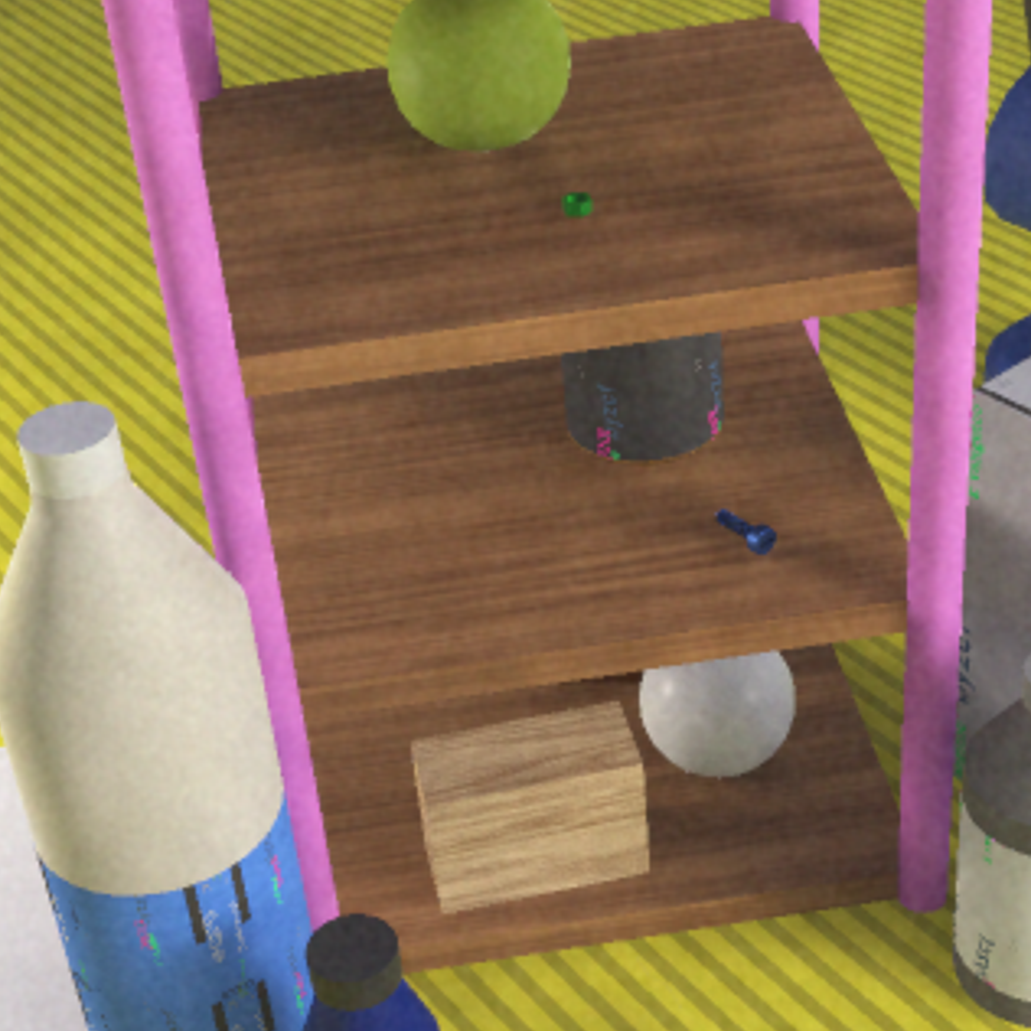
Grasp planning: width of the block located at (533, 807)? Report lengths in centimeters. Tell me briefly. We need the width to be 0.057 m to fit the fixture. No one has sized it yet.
Around 8.8 cm, I'd say.
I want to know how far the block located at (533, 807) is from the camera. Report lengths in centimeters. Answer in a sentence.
That's 87.1 cm.
